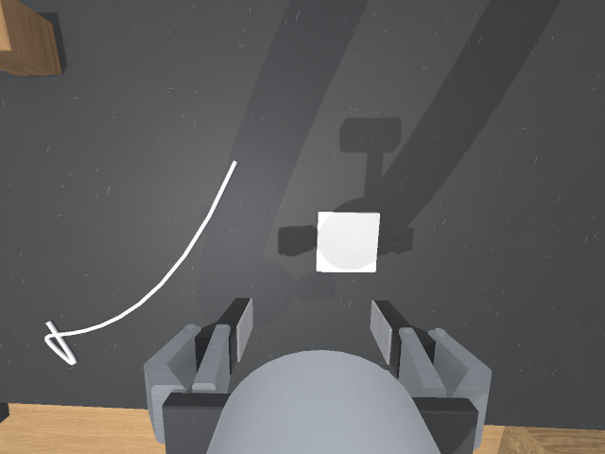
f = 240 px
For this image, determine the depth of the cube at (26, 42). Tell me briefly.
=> 0.196 m or so.
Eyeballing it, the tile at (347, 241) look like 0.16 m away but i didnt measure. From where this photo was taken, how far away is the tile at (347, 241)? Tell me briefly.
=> The tile at (347, 241) sits about 0.255 m away.
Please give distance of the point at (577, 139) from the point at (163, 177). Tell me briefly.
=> roughly 0.436 m
